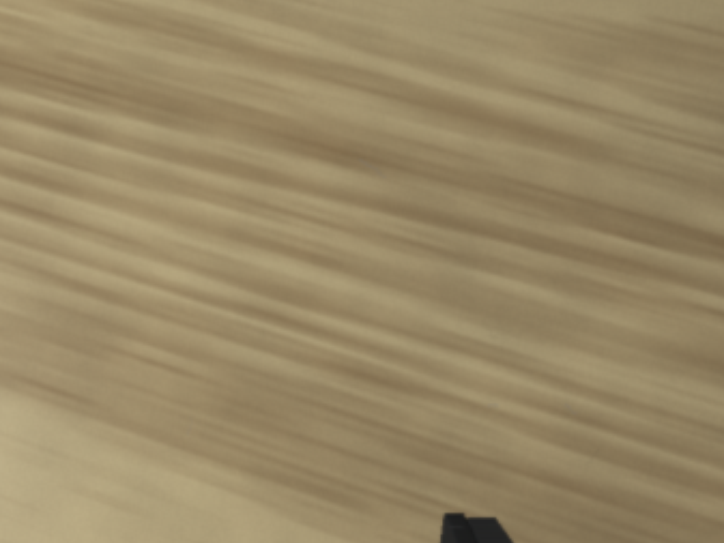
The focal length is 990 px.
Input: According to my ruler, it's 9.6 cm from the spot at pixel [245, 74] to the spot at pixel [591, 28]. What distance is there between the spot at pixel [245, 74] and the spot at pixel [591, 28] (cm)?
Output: It's 9.6 cm, as stated.
